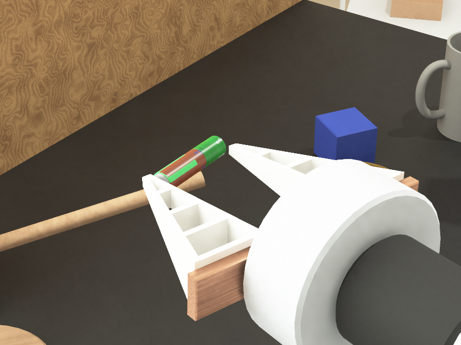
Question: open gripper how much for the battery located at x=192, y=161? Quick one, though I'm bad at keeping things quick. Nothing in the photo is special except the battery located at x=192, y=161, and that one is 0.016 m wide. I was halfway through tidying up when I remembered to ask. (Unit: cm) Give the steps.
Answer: Physical size = 1.6 cm, as given
So the width is 1.6 cm.
